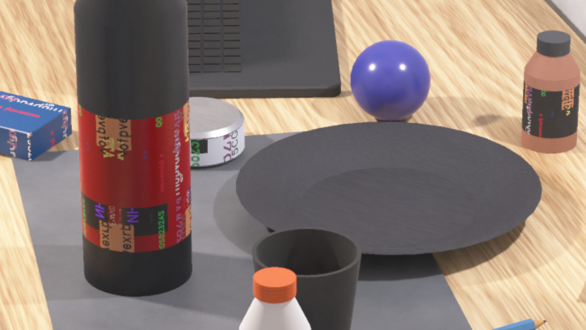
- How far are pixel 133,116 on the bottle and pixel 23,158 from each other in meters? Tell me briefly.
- That's roughly 0.32m.
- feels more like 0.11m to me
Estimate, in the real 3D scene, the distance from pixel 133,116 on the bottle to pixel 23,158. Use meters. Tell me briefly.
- It's about 0.32m.
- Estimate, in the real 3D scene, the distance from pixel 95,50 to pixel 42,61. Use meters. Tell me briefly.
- roughly 0.53m
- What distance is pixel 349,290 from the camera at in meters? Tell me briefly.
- Looks like 1.98m.
